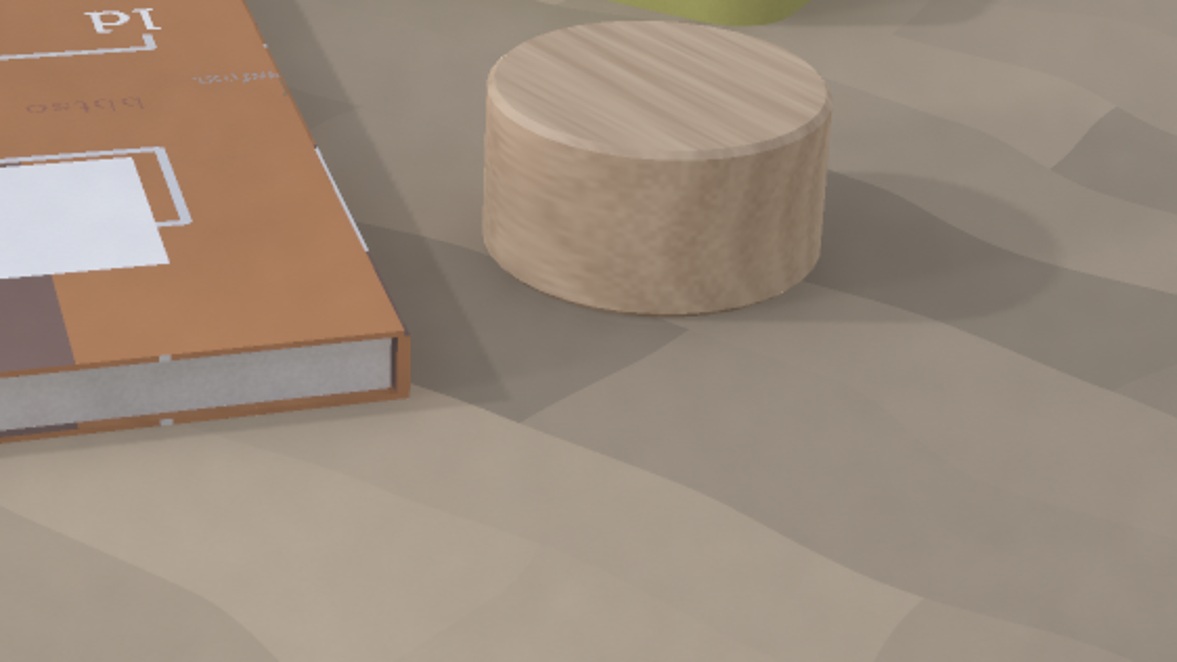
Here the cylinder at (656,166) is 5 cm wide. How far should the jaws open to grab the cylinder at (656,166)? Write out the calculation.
True size ≈ 5.0 cm (your figure)
No estimate is needed, so the answer is 5.0 cm.
